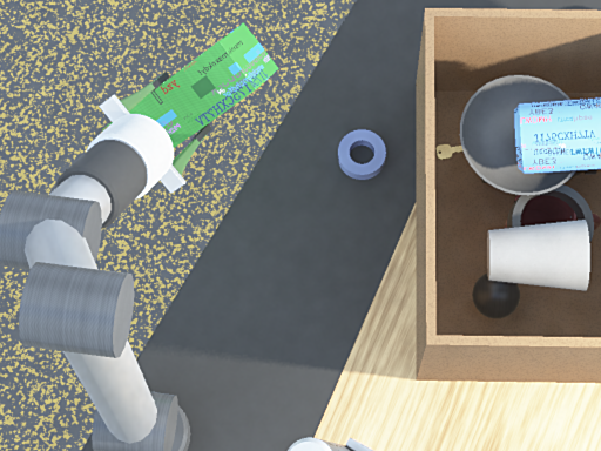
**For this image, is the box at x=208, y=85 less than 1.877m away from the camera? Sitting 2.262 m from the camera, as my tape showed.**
no

